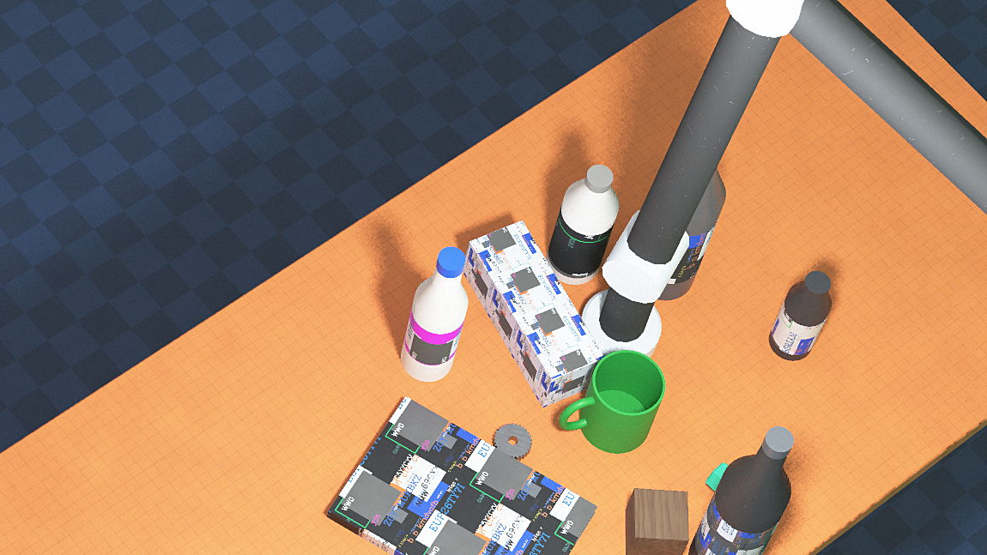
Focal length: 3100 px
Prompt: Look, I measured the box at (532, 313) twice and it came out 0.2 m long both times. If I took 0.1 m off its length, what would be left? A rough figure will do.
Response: 0.1 m.

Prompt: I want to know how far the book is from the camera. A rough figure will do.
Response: 3.3 m.

